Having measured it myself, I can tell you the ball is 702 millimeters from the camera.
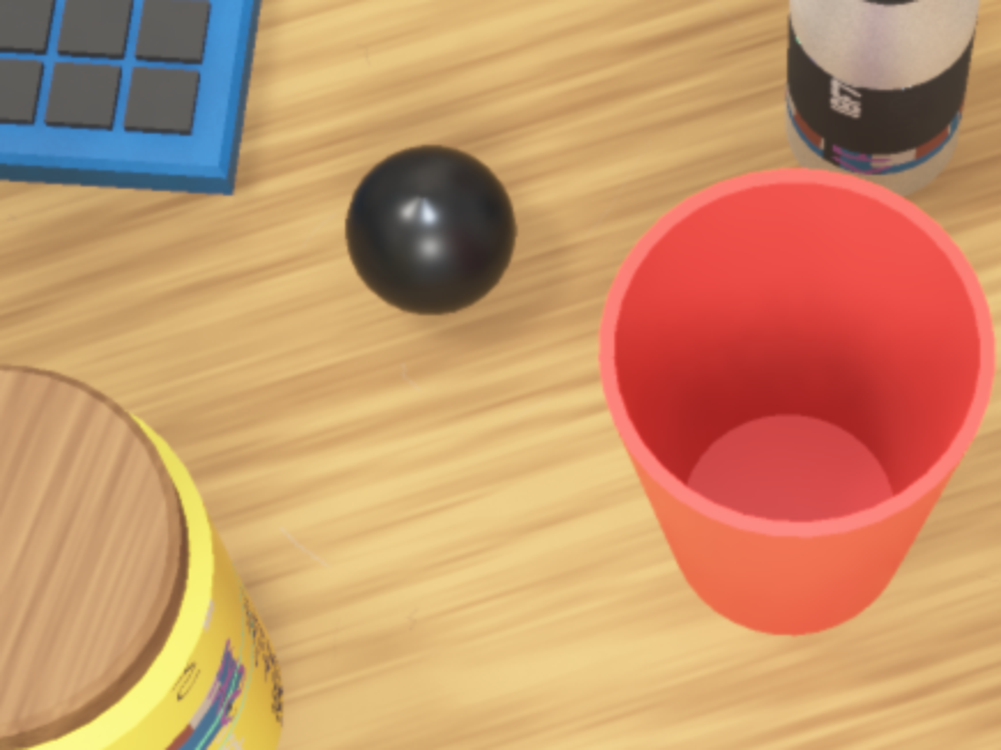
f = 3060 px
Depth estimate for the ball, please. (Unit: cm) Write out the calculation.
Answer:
Depth ≈ 70.2 cm, as given
No estimate is needed, so the answer is 70.2 cm.
